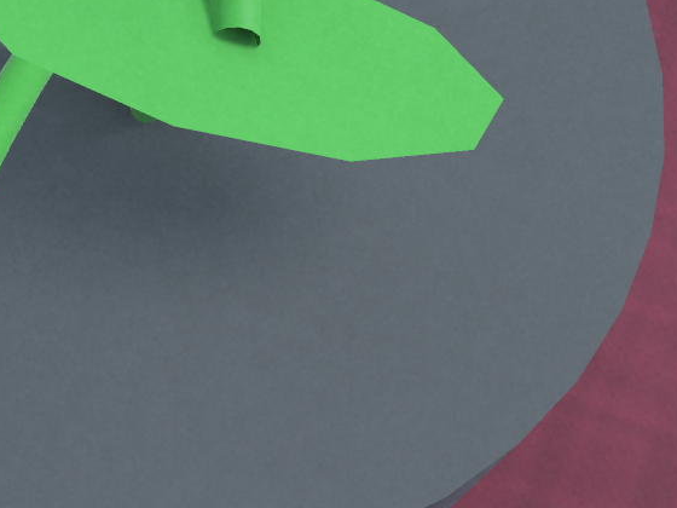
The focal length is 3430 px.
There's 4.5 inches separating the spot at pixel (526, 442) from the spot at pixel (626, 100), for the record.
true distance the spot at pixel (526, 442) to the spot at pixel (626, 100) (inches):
4.5
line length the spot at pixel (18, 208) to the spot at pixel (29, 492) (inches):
1.4
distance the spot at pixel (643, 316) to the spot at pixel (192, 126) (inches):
11.5
